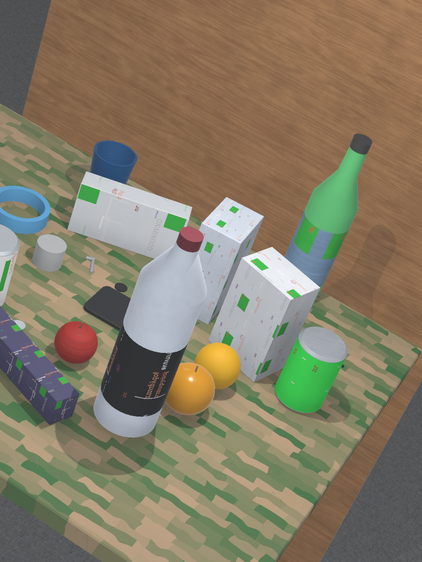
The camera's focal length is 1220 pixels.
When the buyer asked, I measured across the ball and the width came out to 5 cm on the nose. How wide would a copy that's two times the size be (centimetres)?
That would be 10 cm.
